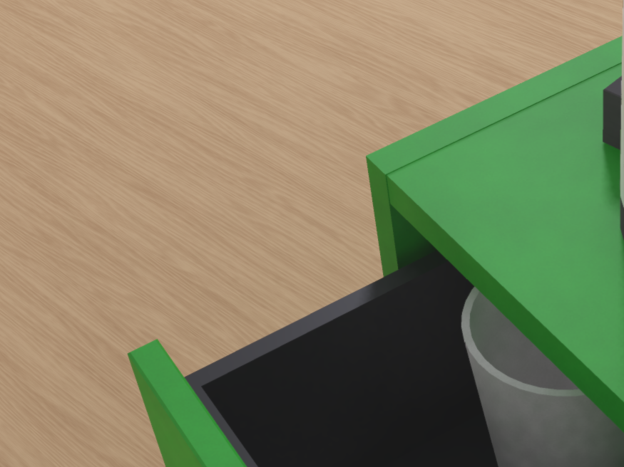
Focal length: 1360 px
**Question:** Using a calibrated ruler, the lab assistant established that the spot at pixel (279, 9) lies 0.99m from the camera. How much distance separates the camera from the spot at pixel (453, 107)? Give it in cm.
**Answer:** It's 87.4cm away.

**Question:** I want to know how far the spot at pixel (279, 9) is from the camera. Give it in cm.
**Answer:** That's 99cm.

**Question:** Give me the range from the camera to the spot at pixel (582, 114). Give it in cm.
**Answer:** That's 44.6cm.

